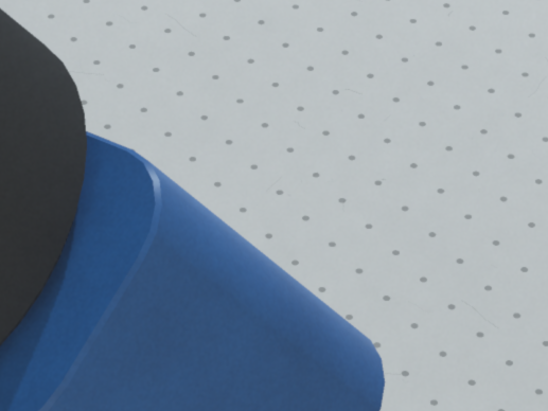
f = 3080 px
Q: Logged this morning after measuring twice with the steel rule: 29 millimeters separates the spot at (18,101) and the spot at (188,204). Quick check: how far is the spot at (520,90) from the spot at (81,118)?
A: 560 millimeters
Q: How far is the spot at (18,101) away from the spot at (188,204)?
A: It comes to 29 millimeters.
